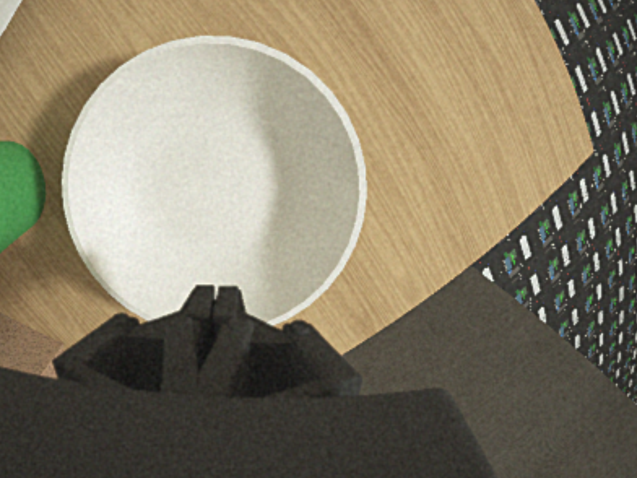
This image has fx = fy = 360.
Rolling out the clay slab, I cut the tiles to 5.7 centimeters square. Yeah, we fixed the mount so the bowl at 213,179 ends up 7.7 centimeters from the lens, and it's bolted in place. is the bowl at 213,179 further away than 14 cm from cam No
